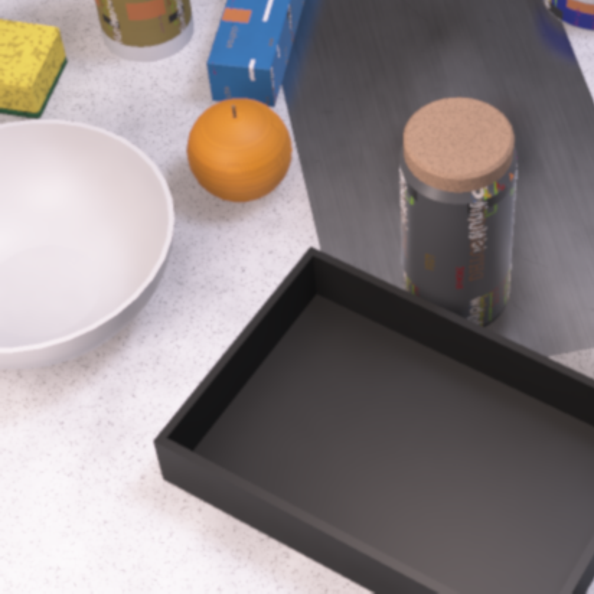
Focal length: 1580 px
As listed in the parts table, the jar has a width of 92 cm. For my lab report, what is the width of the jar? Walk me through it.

92 cm can't be right, so I'll go by the picture.
Distance ~ 91.7 cm
Endpoints: (401, 212), (513, 212)
Size in the image = 513 - 401 = 112 px
True size = distance * size in the image / focal length = 91.7 * 112 / 1580 = 6.5 cm
